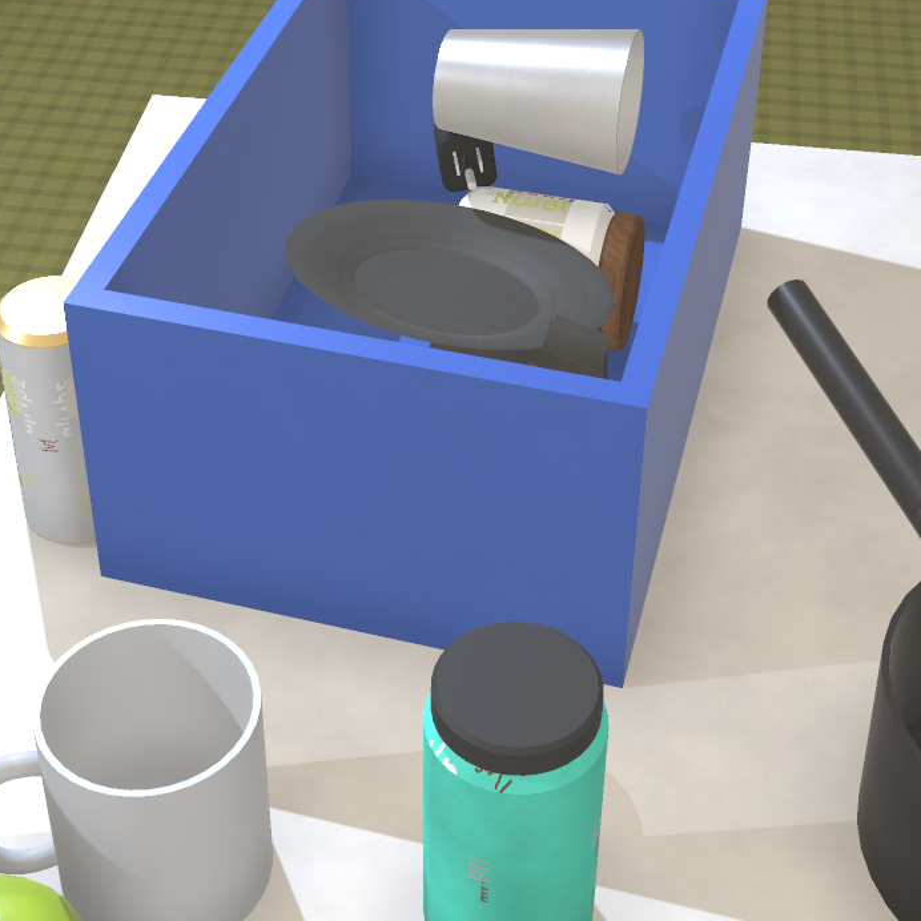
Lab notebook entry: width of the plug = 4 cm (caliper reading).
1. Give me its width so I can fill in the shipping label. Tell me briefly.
The plug has a width of 4 cm.
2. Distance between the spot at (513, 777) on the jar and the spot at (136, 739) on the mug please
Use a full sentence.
Measured point to point, the spot at (513, 777) on the jar and the spot at (136, 739) on the mug are 28 cm apart.
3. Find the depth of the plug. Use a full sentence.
The plug has a depth from the camera of 142 cm.
